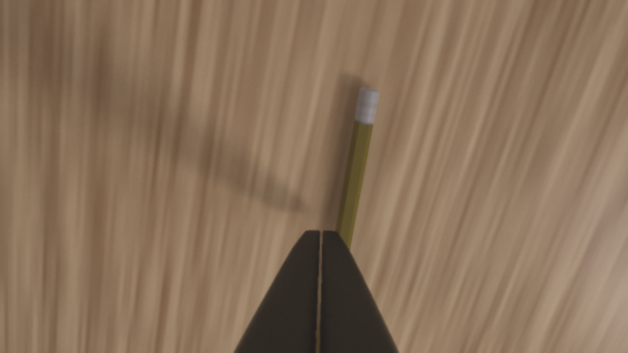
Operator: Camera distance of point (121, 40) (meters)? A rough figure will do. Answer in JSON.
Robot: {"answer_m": 0.15}
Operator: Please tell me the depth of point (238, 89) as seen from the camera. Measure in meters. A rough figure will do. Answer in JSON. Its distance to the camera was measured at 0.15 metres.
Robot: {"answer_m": 0.15}
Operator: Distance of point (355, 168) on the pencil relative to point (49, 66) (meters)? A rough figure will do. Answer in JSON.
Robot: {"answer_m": 0.13}
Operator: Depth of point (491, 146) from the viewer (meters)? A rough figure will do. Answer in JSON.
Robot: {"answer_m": 0.15}
